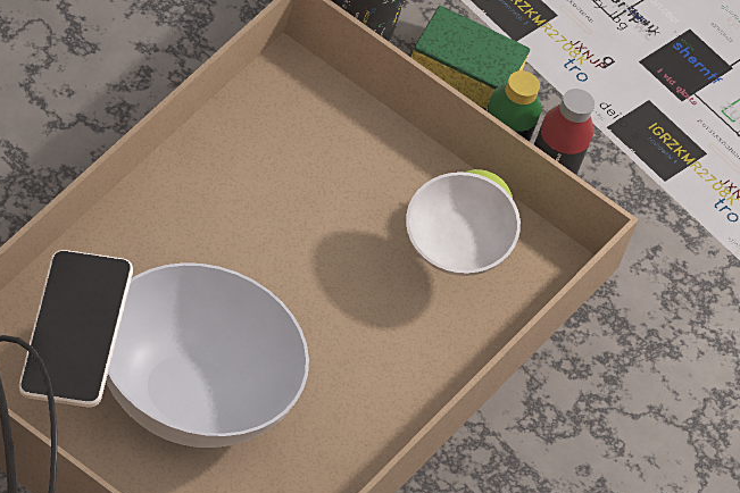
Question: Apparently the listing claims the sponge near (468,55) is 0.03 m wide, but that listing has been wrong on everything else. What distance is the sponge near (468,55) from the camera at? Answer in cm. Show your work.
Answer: True span ≈ 9.2 cm
Endpoints: (425, 30), (508, 79)
Apparent span = √((508 − 425)² + (79 − 30)²) = 96 px
Focal length ≈ 5540 px
Distance from the camera = focal length × true span ÷ apparent span = 5540 × 9.2 ÷ 96 = 530.9 cm
